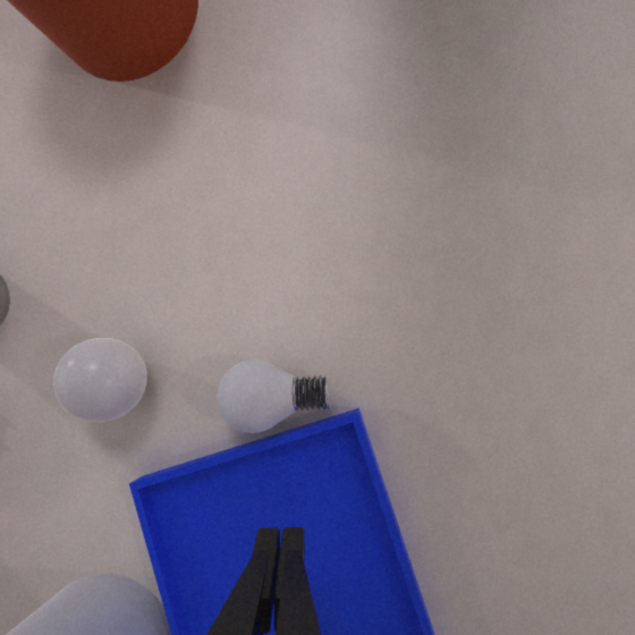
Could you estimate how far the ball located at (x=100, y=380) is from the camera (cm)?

20 centimetres

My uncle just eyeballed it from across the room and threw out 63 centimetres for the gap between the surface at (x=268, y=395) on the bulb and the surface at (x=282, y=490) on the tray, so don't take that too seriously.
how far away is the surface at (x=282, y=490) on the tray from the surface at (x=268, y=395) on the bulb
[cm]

6 centimetres

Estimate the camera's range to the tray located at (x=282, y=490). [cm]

22.3 centimetres

